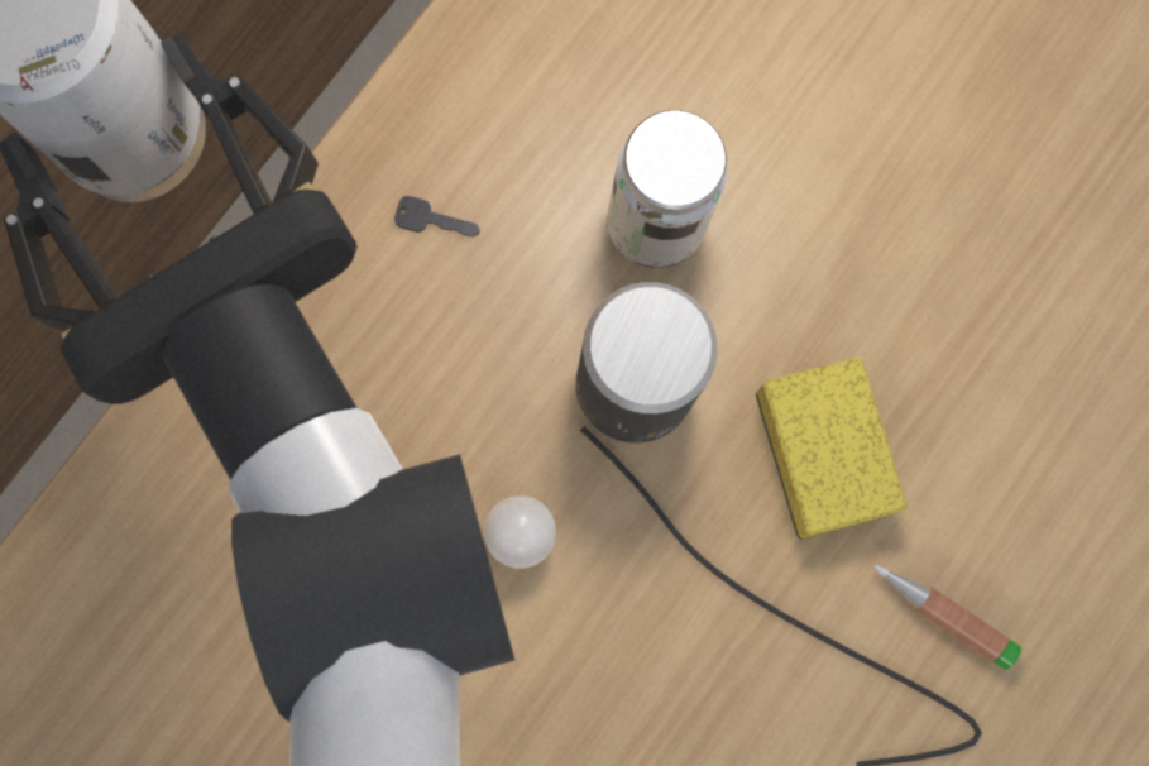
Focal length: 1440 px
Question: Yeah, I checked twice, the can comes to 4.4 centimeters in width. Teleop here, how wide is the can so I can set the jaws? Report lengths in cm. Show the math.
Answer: Physical size = 4.4 cm (from the question)
So the width is 4.4 cm.
